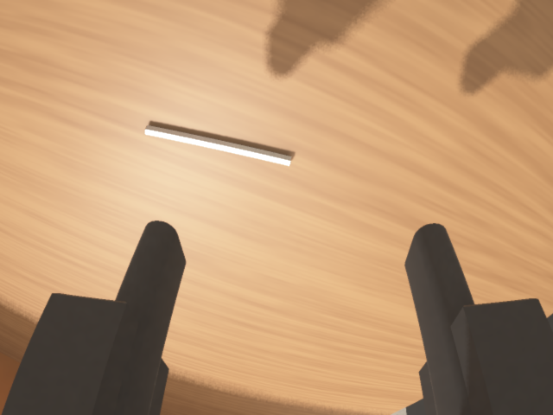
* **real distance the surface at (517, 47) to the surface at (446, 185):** 7.1 cm.
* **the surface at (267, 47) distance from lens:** 12 cm.
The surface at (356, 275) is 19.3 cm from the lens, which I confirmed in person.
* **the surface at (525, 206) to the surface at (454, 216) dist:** 4.3 cm.
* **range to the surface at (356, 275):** 19.3 cm.
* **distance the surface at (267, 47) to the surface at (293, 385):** 29 cm.
